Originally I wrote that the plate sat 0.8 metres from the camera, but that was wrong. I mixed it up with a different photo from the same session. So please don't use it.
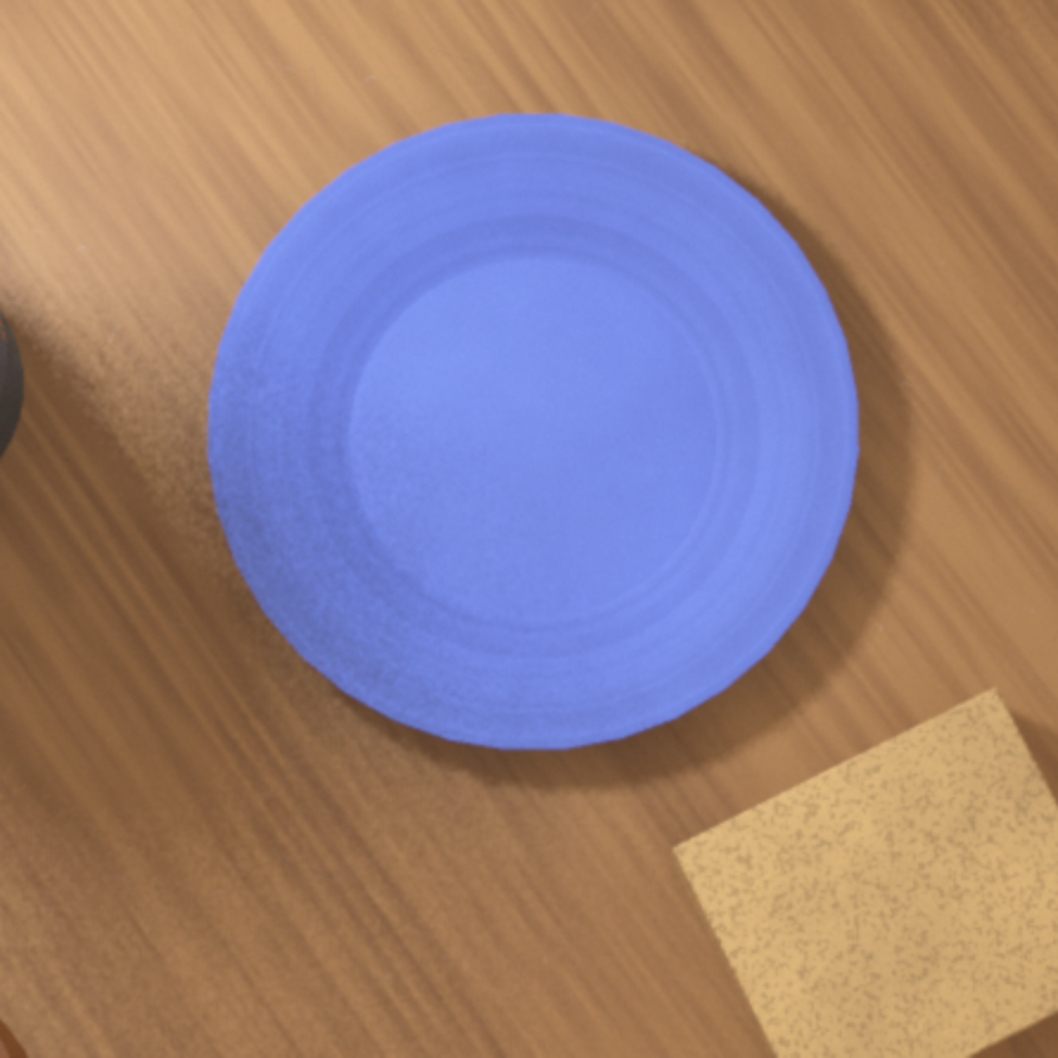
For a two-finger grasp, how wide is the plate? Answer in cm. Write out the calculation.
Distance ≈ 118.4 cm
Edges: (209, 431), (857, 431)
Span in pixels = 857 - 209 = 648 px
Focal length ≈ 3650 px
Actual span = distance · span in pixels / focal length = 118.4 · 648 / 3650 = 21.0 cm
